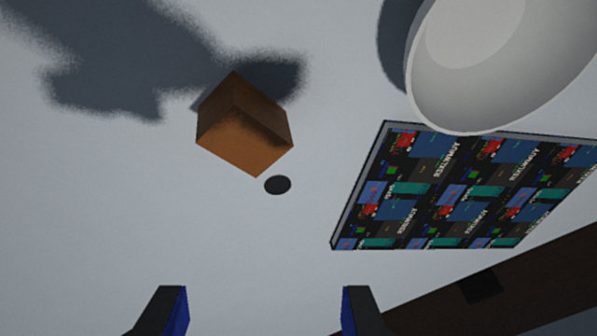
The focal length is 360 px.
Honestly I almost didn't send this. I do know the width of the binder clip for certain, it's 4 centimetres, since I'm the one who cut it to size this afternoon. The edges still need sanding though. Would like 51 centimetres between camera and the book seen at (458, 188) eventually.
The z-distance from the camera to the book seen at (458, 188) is 34 centimetres.
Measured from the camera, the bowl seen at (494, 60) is 25 centimetres away.
